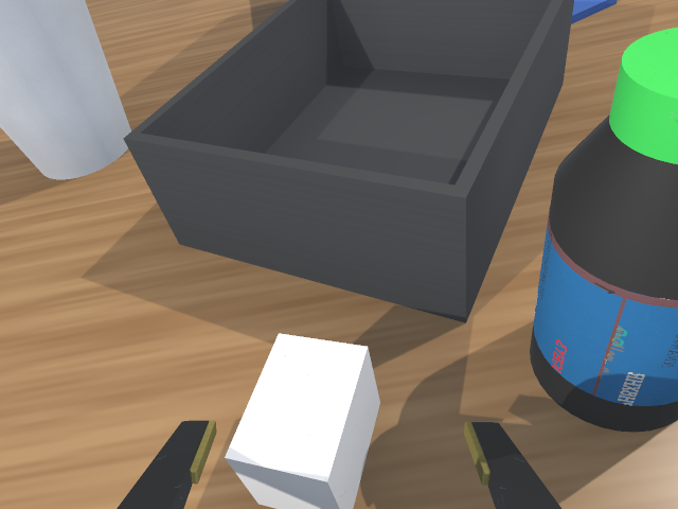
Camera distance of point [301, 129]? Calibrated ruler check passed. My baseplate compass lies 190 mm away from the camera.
290 mm
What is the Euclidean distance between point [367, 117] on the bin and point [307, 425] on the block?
192 mm
